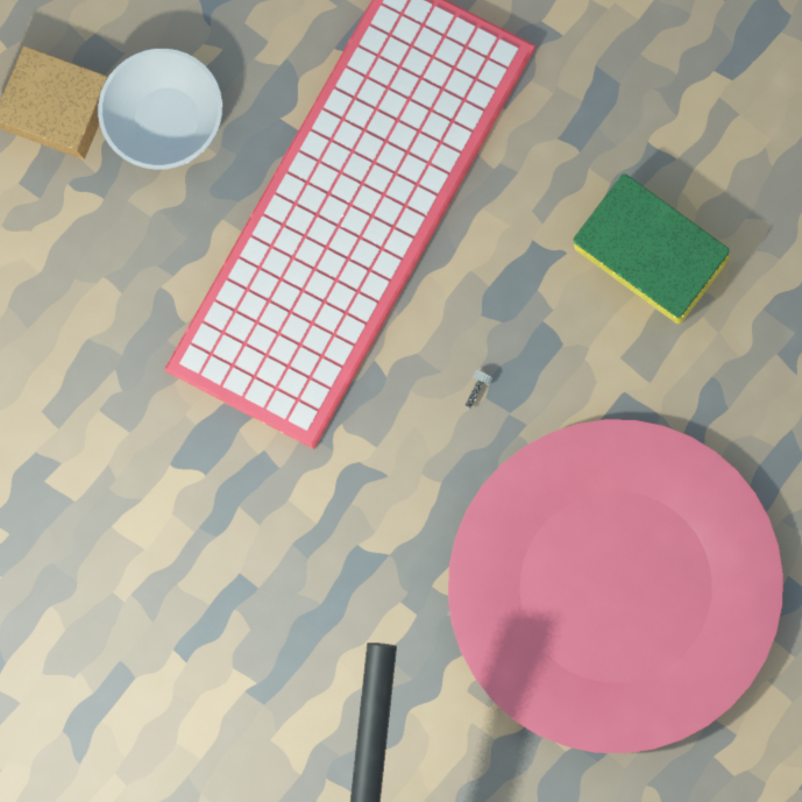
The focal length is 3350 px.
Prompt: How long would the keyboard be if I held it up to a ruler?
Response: 0.36 m

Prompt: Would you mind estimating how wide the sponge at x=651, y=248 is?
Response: 0.07 m

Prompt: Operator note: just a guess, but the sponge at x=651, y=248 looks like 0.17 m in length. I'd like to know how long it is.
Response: 0.1 m

